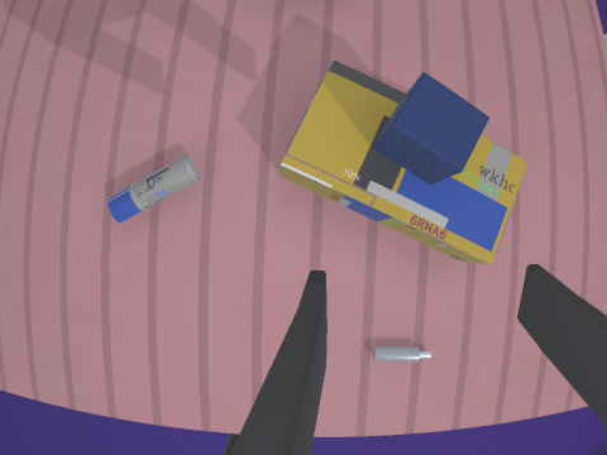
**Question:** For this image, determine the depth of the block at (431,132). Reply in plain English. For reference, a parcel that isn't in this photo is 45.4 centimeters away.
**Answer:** Roughly 18.7 centimeters.

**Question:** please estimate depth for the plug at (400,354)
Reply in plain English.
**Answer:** Estimated at 27.6 centimeters.

